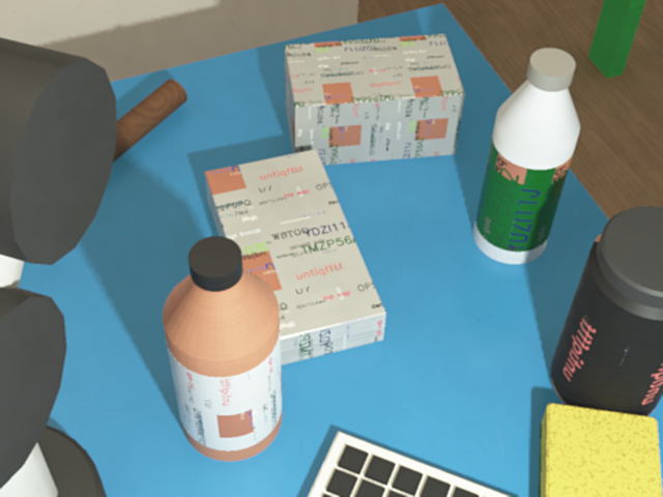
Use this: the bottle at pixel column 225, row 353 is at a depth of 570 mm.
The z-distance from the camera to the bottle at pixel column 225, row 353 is 570 mm.
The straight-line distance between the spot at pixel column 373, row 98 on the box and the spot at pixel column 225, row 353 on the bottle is 301 mm.
